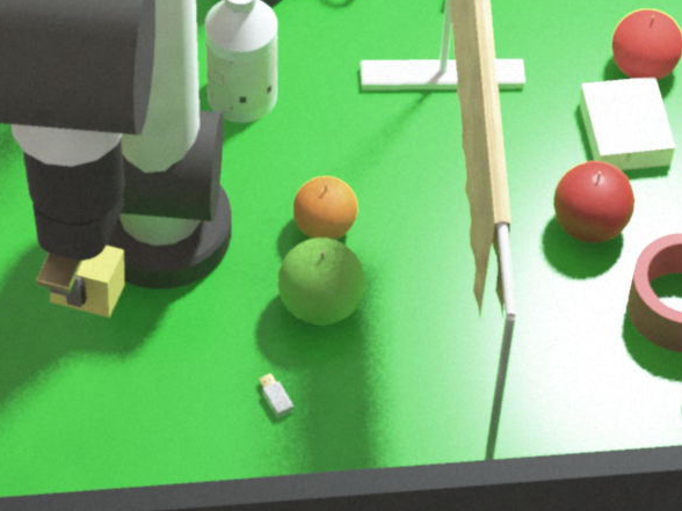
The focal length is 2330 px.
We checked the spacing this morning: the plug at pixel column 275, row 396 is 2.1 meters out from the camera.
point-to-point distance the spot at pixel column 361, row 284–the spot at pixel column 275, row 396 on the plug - 0.13 meters
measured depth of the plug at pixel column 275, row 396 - 2.1 meters
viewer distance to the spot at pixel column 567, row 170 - 2.2 meters
